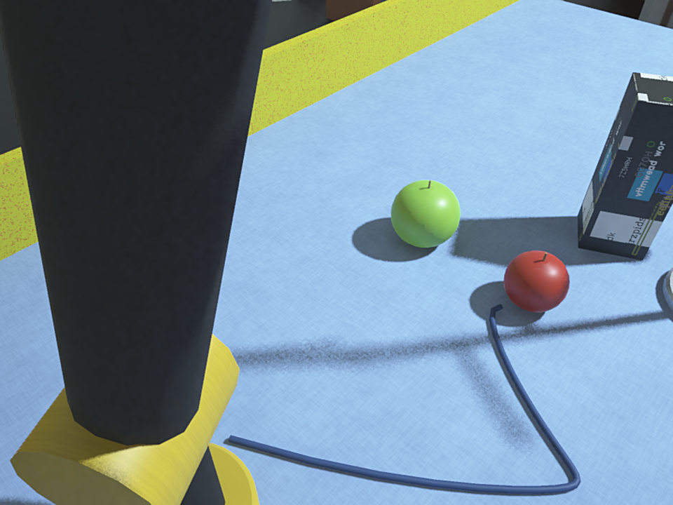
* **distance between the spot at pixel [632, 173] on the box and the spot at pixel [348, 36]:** 0.511 m.
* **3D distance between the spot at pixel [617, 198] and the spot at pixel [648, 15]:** 2.639 m.
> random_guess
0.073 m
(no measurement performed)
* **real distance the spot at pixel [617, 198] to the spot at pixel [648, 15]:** 2.639 m.
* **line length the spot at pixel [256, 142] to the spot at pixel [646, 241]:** 0.534 m.
